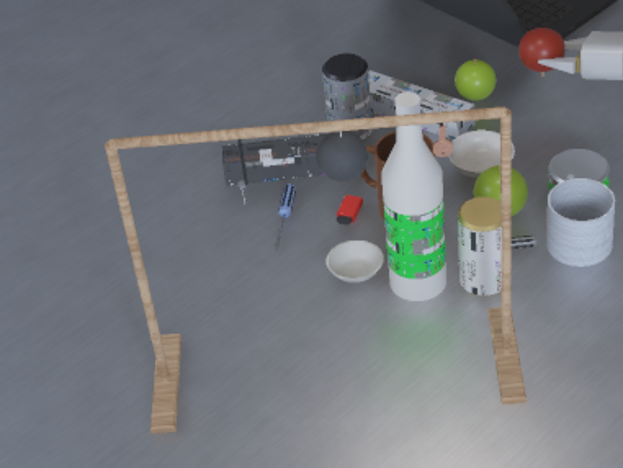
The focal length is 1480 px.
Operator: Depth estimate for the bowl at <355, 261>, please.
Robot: 6.6 ft
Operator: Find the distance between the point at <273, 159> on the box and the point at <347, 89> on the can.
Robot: 0.5 ft
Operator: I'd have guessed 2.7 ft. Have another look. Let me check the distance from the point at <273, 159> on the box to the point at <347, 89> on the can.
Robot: 0.5 ft
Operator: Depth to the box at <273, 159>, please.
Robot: 7 ft
